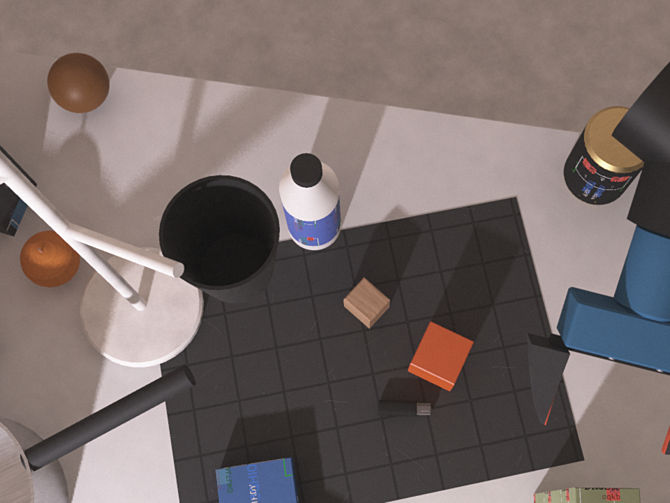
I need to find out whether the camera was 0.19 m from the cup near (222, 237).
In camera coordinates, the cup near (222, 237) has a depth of 0.804 m.
